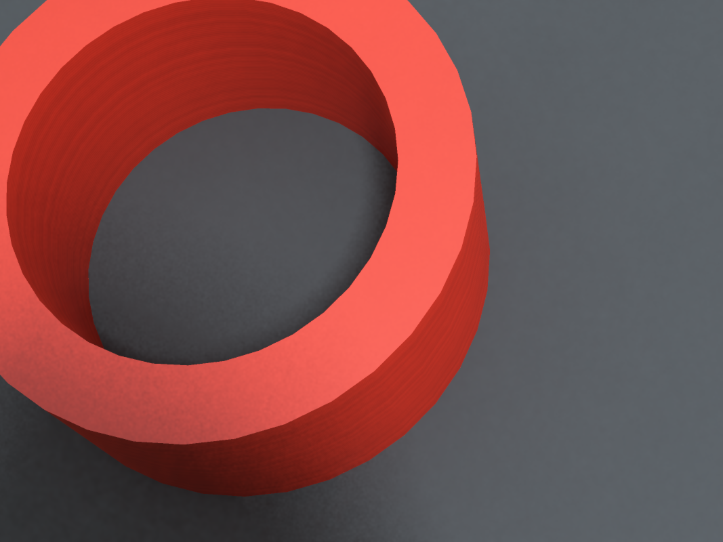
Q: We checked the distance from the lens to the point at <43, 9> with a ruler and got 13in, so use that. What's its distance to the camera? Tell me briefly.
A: 13in, going by the figure you gave.
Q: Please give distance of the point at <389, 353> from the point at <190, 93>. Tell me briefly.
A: 5in
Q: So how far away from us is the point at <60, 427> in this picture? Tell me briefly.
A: 14in.
